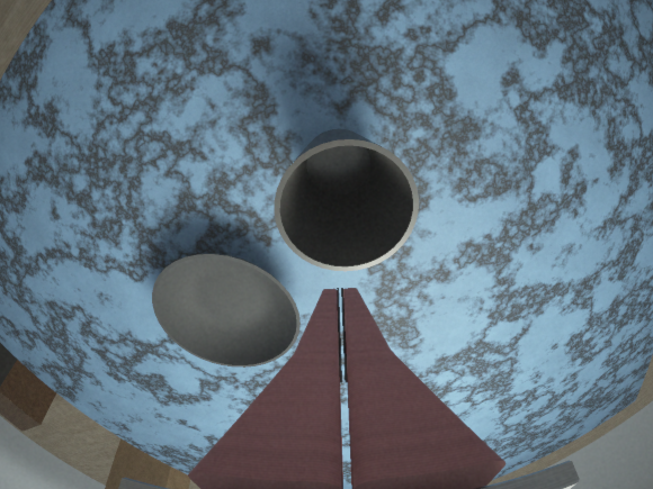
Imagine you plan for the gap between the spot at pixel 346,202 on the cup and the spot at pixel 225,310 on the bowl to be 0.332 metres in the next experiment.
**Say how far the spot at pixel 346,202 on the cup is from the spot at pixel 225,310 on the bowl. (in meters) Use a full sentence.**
In the real scene, the spot at pixel 346,202 on the cup and the spot at pixel 225,310 on the bowl are separated by 0.158 metres, point to point.

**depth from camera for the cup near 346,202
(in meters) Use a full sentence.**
The distance from the camera to the cup near 346,202 is 0.236 metres.

